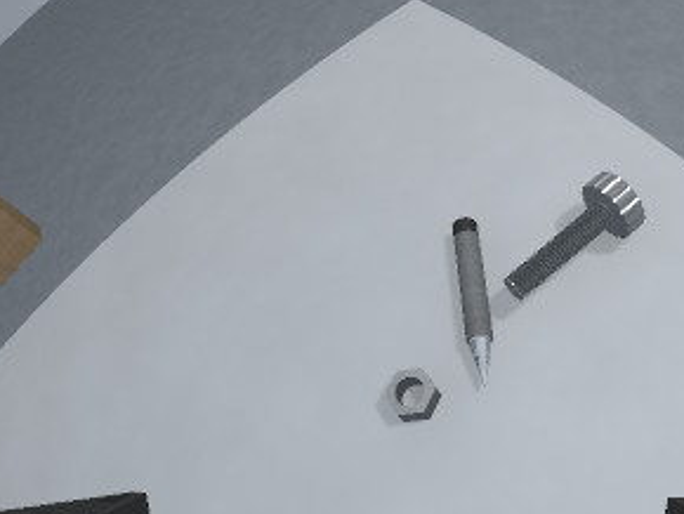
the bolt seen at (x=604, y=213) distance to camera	31 centimeters.
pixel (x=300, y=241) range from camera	42 centimeters.
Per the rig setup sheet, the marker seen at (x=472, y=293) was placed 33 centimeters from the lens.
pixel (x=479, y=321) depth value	32 centimeters.
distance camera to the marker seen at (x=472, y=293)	33 centimeters.
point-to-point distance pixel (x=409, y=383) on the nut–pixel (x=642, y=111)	126 centimeters.
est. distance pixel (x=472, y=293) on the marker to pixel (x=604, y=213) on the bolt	9 centimeters.
